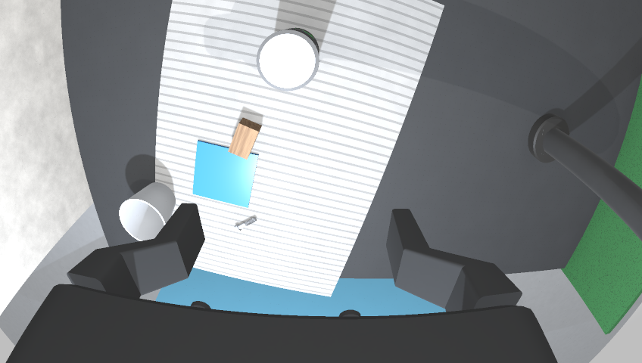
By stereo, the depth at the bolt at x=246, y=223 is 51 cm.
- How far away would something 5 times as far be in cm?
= 255
